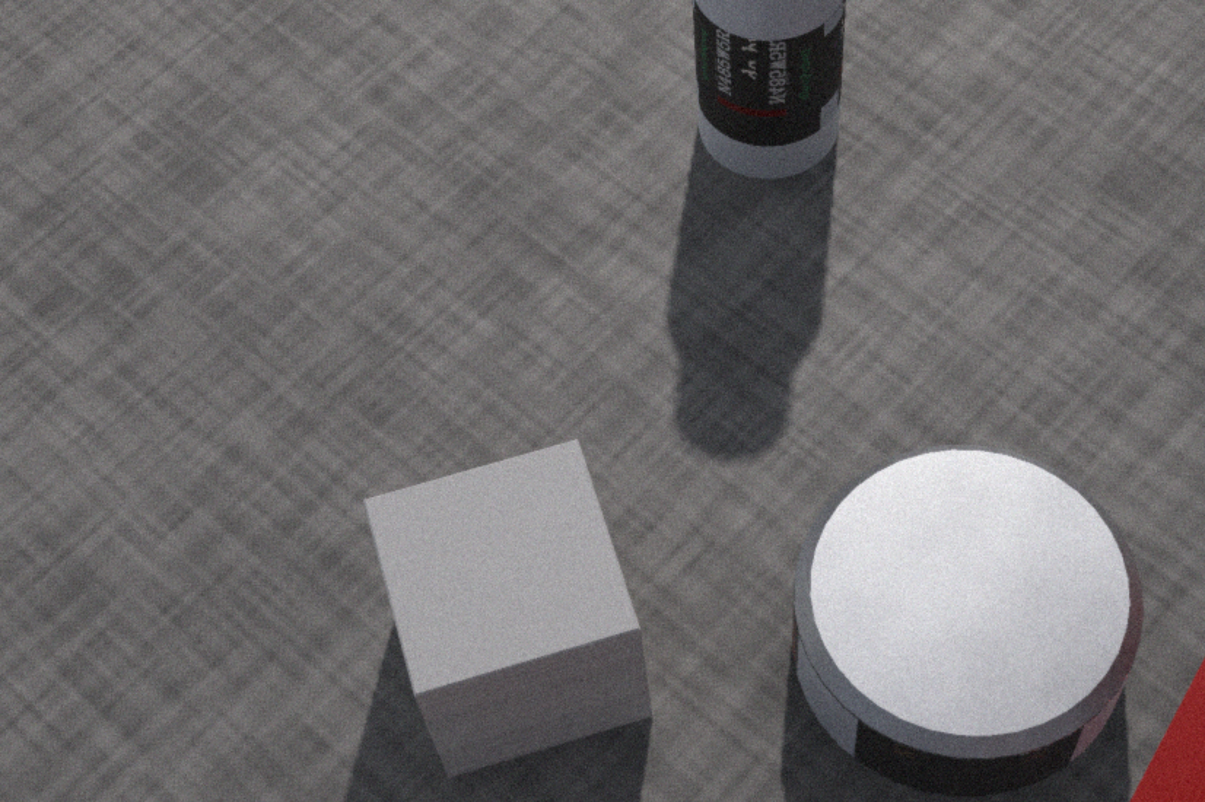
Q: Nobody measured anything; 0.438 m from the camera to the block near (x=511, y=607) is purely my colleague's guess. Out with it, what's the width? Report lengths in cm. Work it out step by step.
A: Depth ≈ 44.4 cm
Edges: (400, 640), (621, 577)
Apparent span = √((621 − 400)² + (640 − 577)²) = 230 px
Focal length ≈ 1910 px
Real span = depth × apparent span / focal length = 44.4 × 230 / 1910 = 5.3 cm
